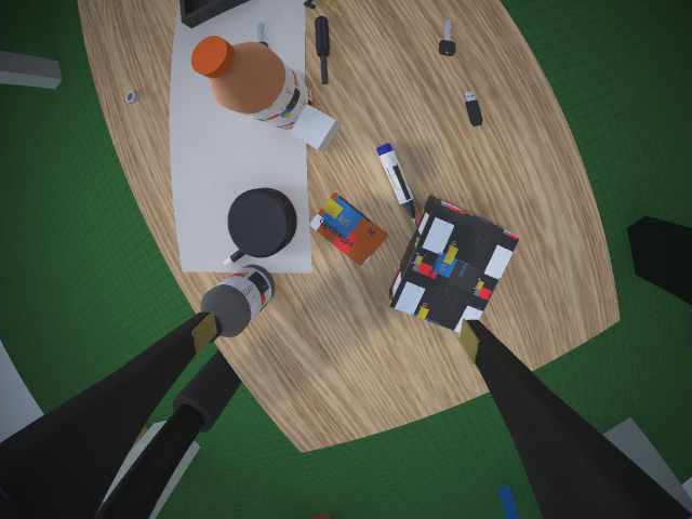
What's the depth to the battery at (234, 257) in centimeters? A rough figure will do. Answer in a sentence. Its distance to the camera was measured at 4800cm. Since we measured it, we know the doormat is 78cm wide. That 4800cm doesn't fit this picture. I'd estimate 42cm.
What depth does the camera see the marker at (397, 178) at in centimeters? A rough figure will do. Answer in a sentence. I'd estimate 36cm.
